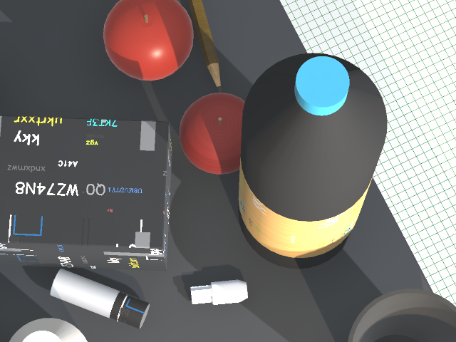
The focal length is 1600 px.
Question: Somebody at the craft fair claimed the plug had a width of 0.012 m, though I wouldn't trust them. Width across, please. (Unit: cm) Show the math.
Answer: Distance from the camera: about 116.8 cm
Edge pixels: (218, 281), (220, 303)
Span in the image = sqrt((220 - 218)^2 + (303 - 281)^2) = 22 px
Actual span = distance from the camera * span in the image / focal length = 116.8 * 22 / 1600 = 1.6 cm
